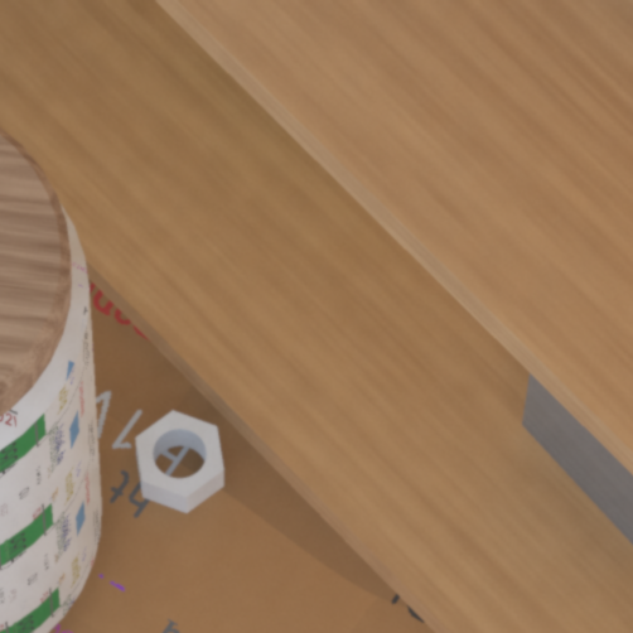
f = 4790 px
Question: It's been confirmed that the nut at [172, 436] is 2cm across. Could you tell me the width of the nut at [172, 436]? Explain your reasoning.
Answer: Actual size ≈ 2.0 cm (as stated)
No estimate is needed, so the answer is 2.0 cm.
